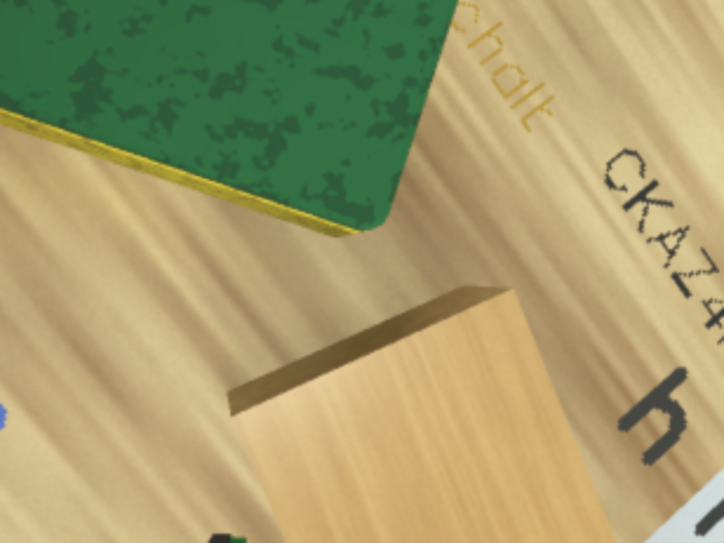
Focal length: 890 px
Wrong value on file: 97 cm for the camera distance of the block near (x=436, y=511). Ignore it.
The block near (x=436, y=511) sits 11.7 cm from the camera.
